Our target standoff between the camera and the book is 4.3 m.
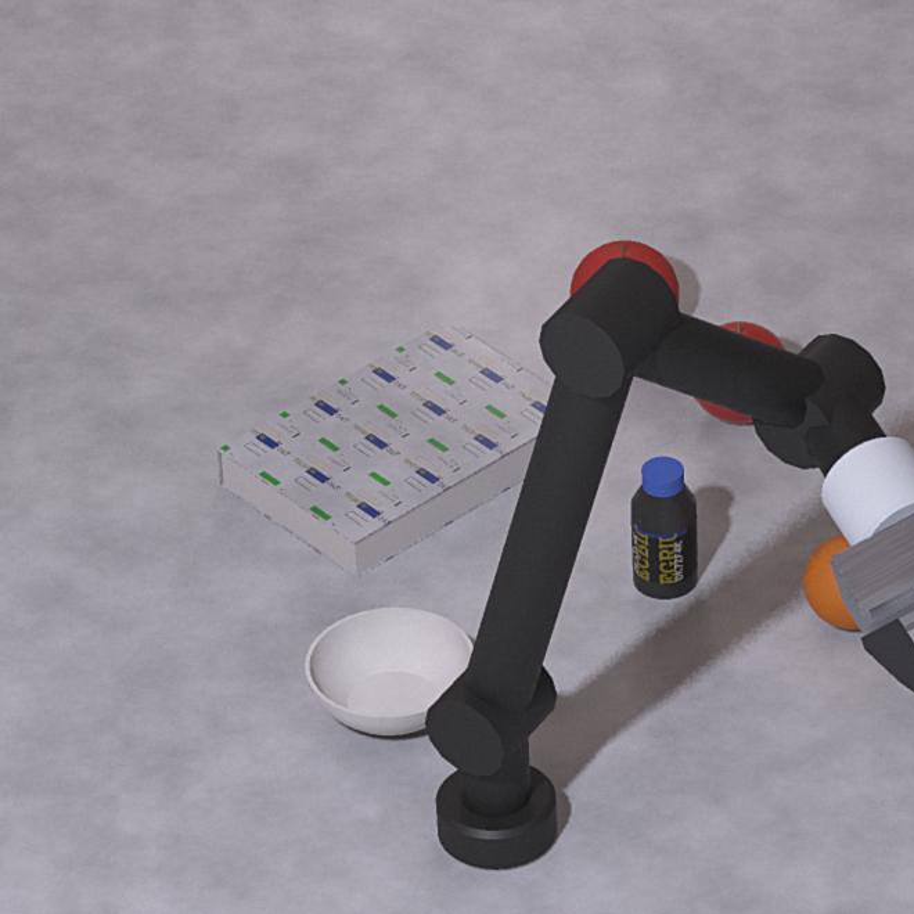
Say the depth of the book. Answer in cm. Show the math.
Real size ≈ 22.9 cm
Opposite edges: (273, 521), (532, 375)
Apparent size = √((532 − 273)² + (521 − 375)²) = 297 px
Focal length ≈ 5860 px
Depth = focal length × real size / apparent size = 5860 × 22.9 / 297 = 451.8 cm
